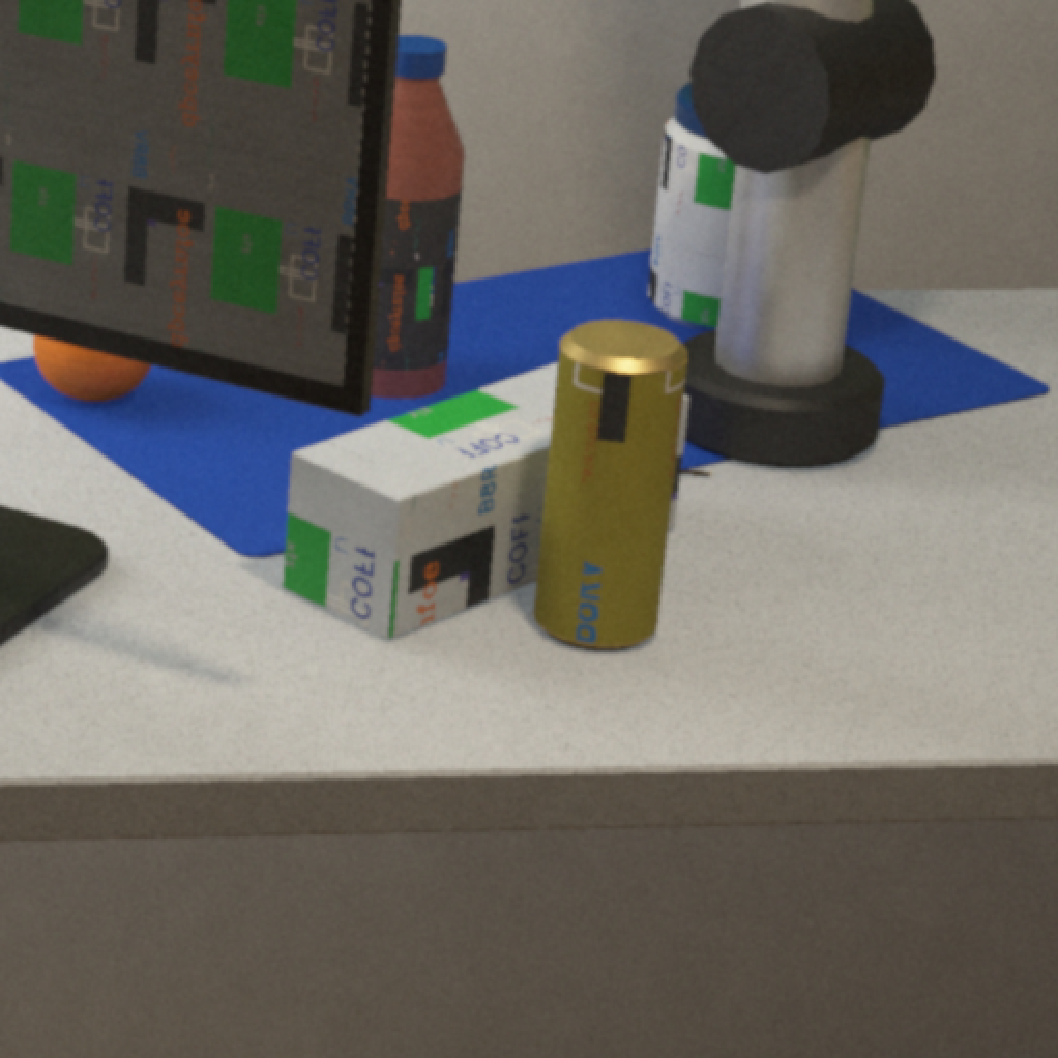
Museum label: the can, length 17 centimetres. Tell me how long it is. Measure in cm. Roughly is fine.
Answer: 17 centimetres end to end.
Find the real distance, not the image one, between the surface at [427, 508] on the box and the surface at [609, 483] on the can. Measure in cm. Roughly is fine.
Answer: It comes to 9 centimetres.
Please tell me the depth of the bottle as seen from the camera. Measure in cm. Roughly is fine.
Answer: Depth: 215 centimetres.
